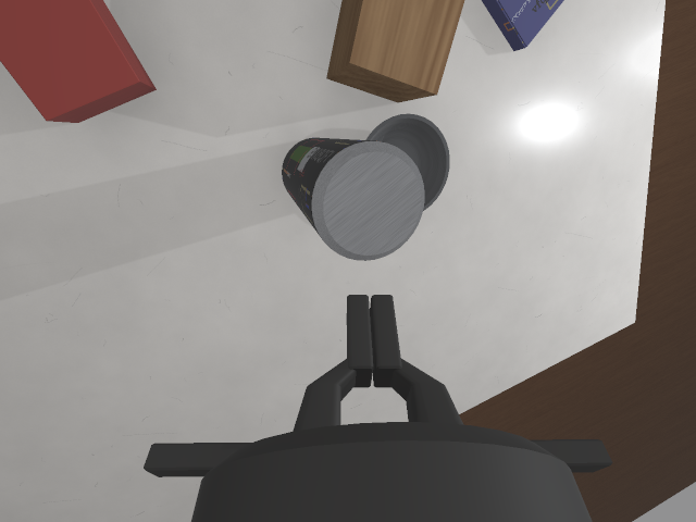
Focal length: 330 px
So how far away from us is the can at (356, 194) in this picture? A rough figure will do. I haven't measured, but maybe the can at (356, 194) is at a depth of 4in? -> ~5in
